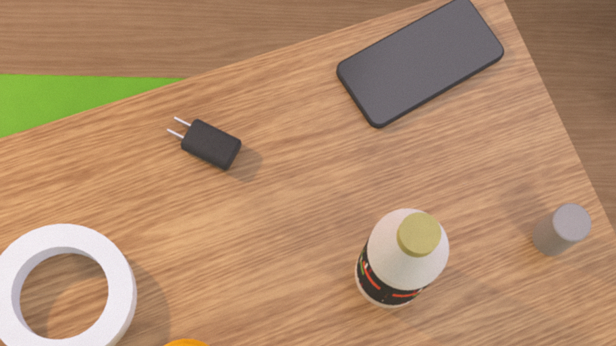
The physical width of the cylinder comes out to 32mm.
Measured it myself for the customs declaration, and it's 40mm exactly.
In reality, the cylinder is 40mm wide.
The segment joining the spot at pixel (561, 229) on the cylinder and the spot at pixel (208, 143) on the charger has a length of 388mm.
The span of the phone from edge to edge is 93mm.
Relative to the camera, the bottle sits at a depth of 743mm.
